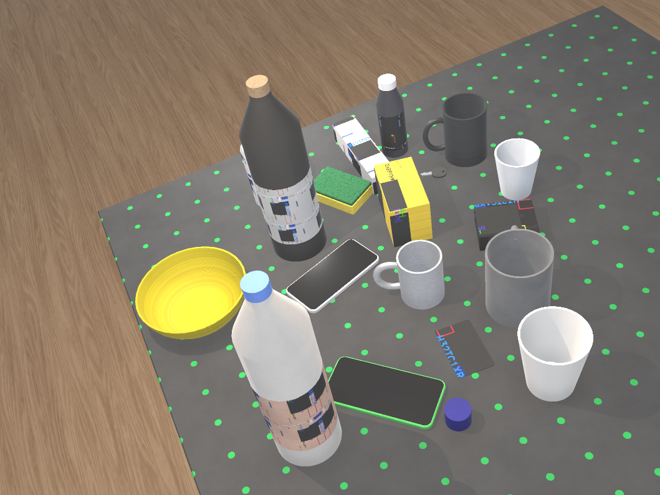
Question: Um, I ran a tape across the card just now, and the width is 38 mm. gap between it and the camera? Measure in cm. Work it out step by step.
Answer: True size ≈ 3.8 cm (your figure)
Edge pixels: (447, 357), (480, 340)
Size in the image = √((480 - 447)² + (357 - 340)²) = 37 px
Focal length ≈ 760 px
Distance = focal length · true size / size in the image = 760 · 3.8 / 37 = 78.1 cm
